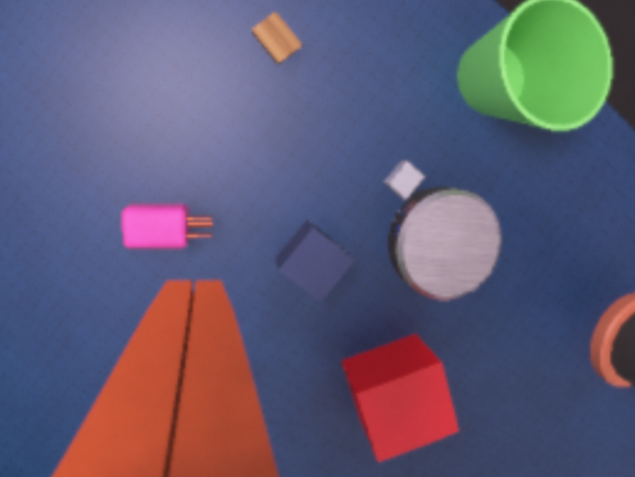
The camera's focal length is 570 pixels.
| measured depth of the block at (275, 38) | 0.4m |
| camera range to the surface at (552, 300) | 0.48m |
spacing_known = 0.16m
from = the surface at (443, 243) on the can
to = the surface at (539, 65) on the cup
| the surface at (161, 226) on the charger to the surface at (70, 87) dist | 0.13m |
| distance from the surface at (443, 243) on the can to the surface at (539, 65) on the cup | 0.16m |
